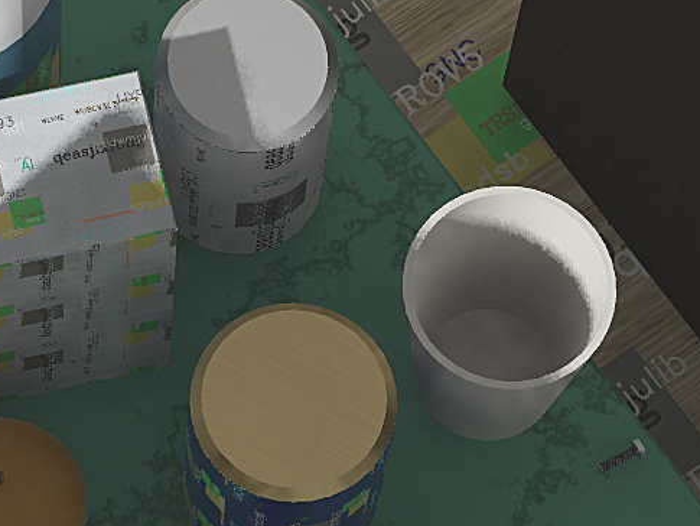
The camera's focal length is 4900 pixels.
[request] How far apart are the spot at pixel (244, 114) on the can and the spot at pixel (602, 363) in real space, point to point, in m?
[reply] 0.83 m.
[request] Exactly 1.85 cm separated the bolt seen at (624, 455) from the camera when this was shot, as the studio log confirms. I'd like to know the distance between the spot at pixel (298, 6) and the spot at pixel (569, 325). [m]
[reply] 0.16 m.
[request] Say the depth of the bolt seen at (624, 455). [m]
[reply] I think there's been a mix-up: it looks like 1.85 m, not 1.85 cm.
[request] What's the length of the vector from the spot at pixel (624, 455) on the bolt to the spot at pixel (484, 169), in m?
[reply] 0.76 m.
